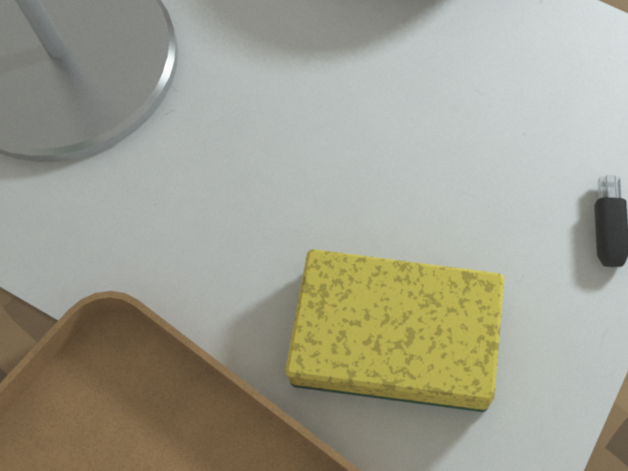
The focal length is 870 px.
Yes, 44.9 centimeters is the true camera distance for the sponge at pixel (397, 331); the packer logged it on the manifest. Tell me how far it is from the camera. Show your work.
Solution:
Distance = 44.9 cm (from the question)
No estimate is needed, so the answer is 44.9 cm.
